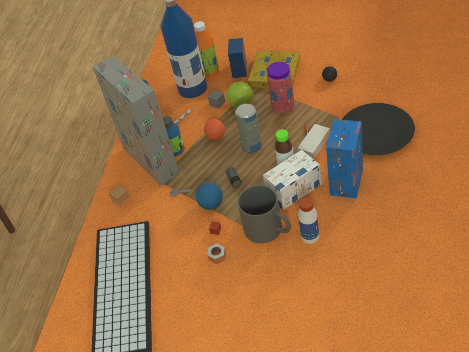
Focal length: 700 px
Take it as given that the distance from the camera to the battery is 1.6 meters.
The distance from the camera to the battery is 1.6 meters.
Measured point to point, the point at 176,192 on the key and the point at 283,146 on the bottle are 0.3 meters apart.
